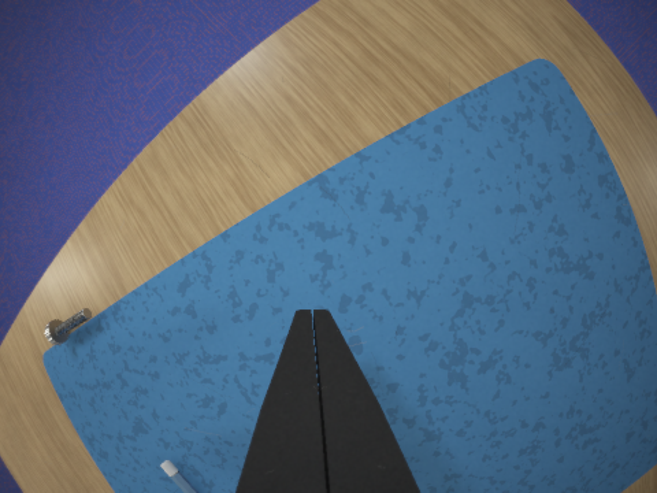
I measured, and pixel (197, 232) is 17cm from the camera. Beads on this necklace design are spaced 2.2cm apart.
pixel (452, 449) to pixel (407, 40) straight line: 21.9cm
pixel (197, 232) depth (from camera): 17cm
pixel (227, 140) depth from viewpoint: 16.6cm
